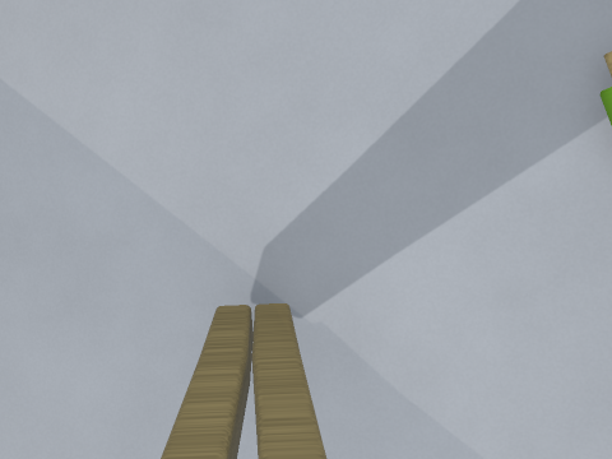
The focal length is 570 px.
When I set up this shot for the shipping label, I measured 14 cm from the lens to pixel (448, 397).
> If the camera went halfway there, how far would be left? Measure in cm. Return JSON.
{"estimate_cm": 7}
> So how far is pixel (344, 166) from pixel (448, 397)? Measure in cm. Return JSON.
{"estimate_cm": 6.1}
